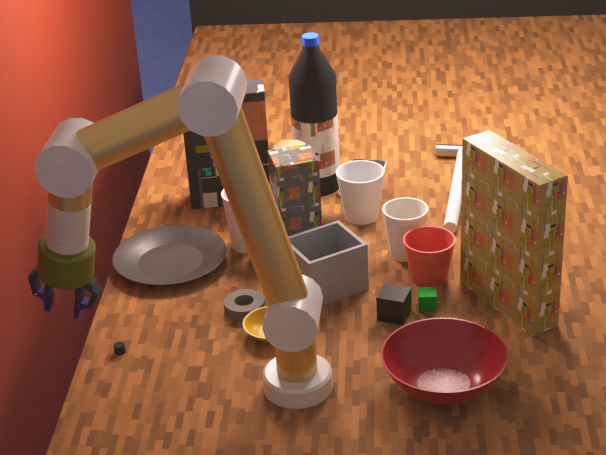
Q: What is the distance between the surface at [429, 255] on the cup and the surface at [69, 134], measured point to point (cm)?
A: 67
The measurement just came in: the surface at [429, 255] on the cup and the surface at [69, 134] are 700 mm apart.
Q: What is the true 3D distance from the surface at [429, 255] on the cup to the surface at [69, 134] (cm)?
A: 70
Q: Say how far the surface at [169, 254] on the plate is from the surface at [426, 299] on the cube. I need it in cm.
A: 51
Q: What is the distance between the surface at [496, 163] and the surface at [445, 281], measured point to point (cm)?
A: 29
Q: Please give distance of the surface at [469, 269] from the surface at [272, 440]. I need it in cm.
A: 52
